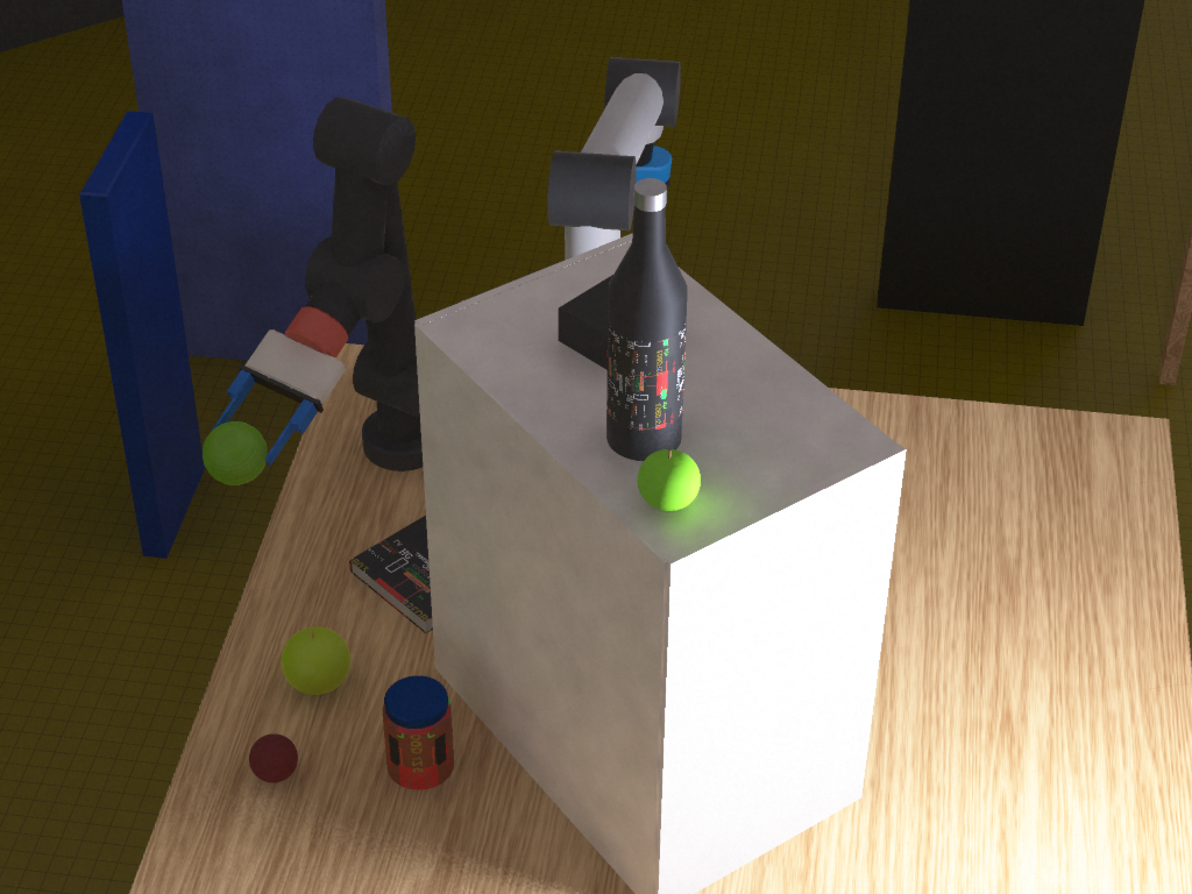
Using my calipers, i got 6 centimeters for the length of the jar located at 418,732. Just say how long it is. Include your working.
Actual span ≈ 6.0 cm (from the question)
So the length is 6.0 cm.
